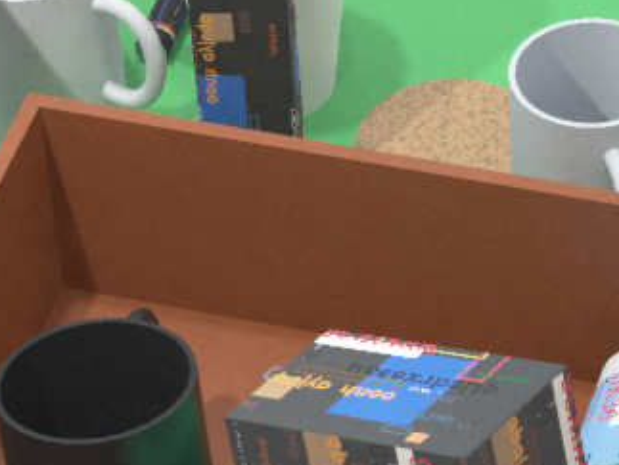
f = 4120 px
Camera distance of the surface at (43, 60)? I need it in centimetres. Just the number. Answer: 202
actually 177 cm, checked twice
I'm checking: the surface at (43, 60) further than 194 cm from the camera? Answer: no
